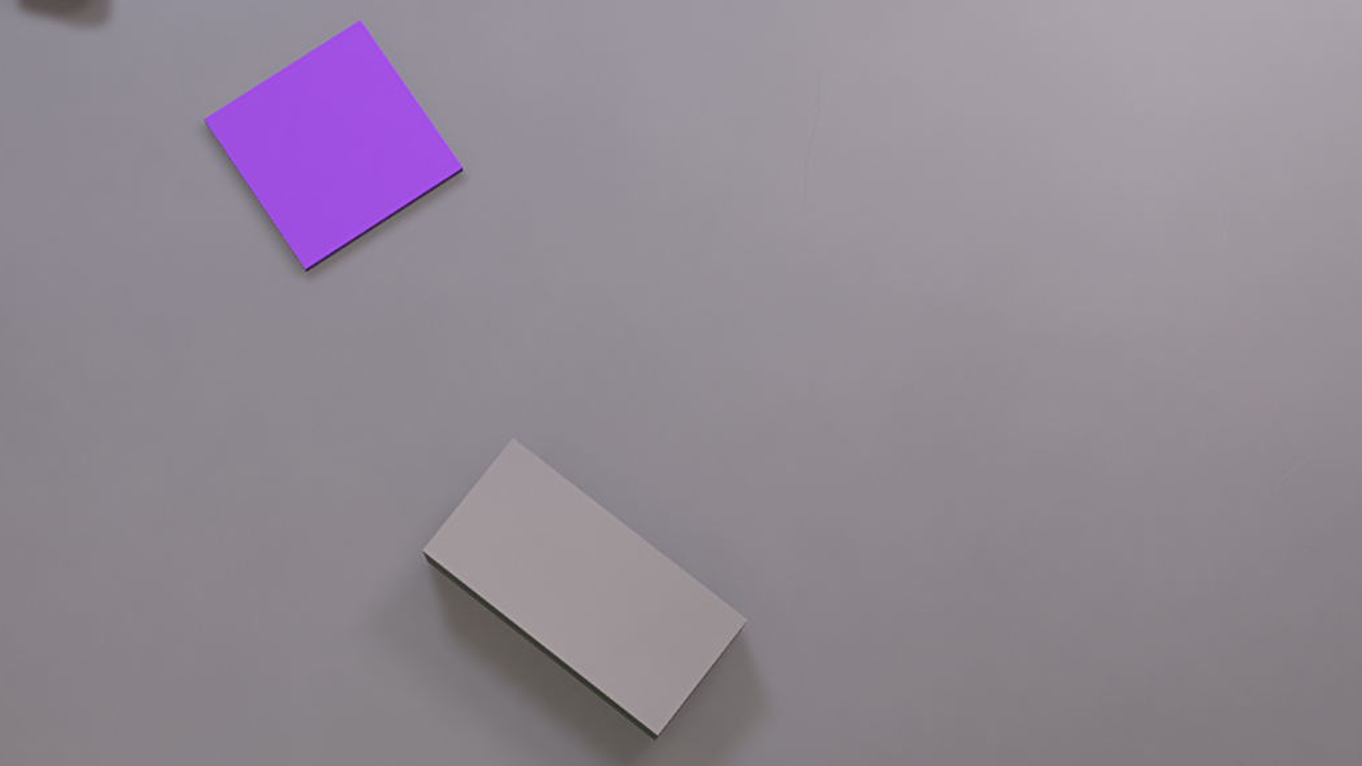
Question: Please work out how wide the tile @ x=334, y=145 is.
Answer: 48mm

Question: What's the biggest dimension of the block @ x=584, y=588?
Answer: 72mm

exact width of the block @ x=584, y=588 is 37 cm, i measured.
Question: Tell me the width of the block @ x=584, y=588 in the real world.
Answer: About 37mm, going by the photo. Is 37 cm a typo?

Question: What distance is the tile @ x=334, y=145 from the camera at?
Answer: 603mm

